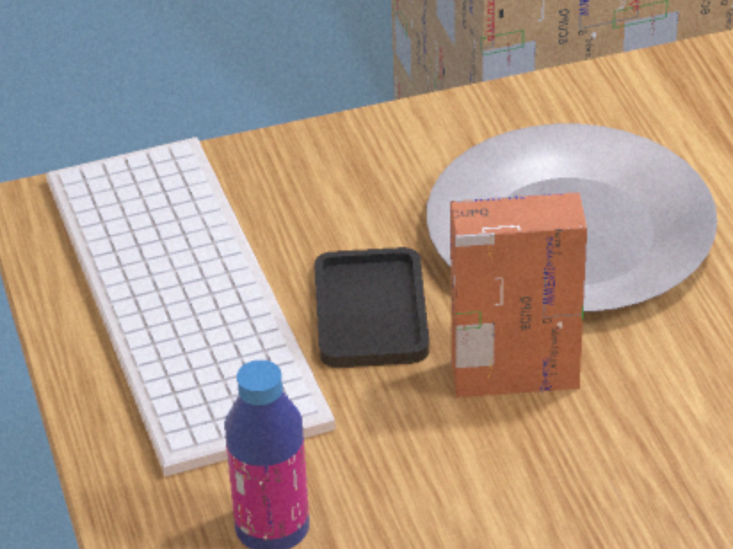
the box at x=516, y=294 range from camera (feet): 5.3
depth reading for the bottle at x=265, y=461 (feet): 5
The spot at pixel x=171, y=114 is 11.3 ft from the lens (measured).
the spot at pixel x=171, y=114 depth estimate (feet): 11.3
